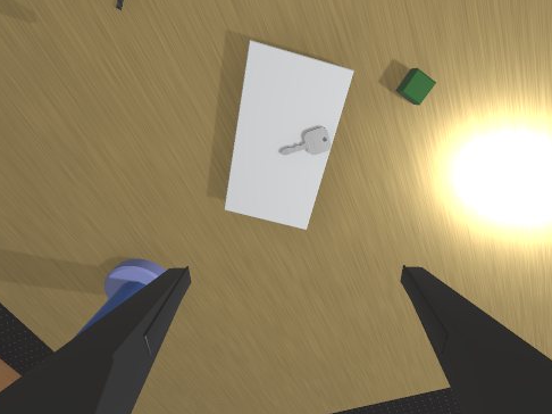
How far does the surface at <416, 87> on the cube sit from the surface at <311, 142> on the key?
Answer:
~10.5 cm
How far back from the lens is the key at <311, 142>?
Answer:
~28.8 cm
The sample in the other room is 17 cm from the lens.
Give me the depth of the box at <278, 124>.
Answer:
~28.9 cm
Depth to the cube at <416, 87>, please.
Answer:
~26.7 cm
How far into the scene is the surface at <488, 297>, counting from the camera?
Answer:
~36.4 cm
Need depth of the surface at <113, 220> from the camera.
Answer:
~37.9 cm
